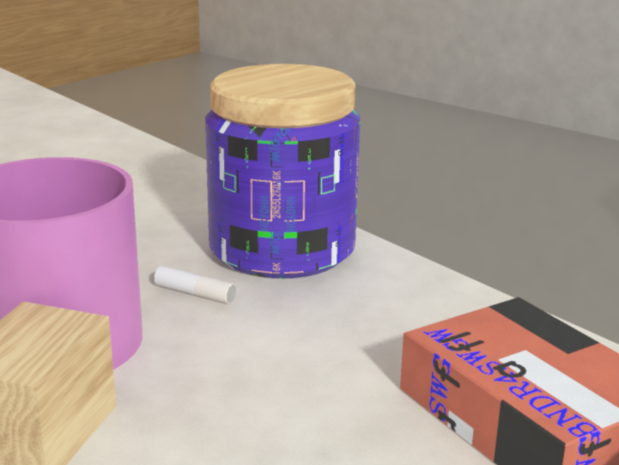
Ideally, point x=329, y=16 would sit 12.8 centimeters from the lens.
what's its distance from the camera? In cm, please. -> about 356 centimeters
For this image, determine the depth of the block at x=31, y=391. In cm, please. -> about 32.5 centimeters
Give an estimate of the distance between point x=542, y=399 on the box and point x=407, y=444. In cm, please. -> about 5.6 centimeters
